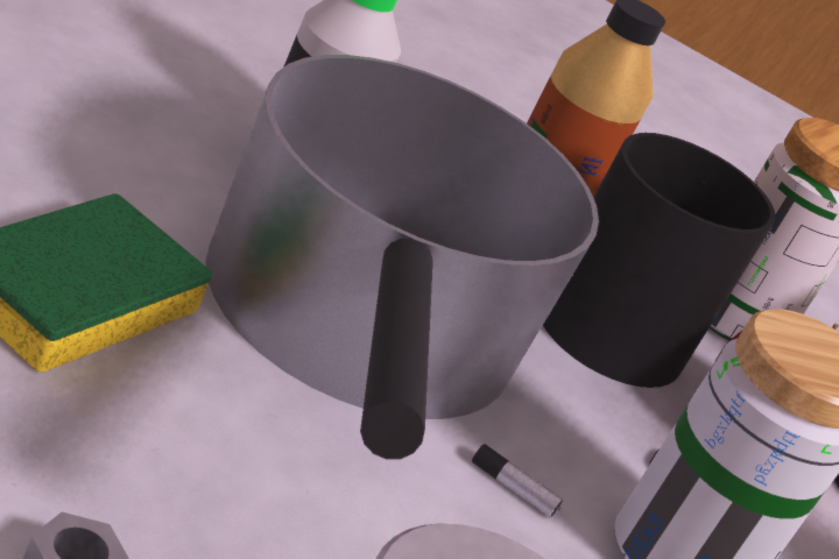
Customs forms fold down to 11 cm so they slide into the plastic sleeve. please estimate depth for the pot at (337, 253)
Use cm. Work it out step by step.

Actual size ≈ 16.0 cm
Opposite edges: (240, 163), (534, 337)
Size in the image = √((534 − 240)² + (337 − 163)²) = 342 px
Focal length ≈ 1660 px
Depth = focal length × actual size ÷ size in the image = 1660 × 16.0 ÷ 342 = 77.7 cm
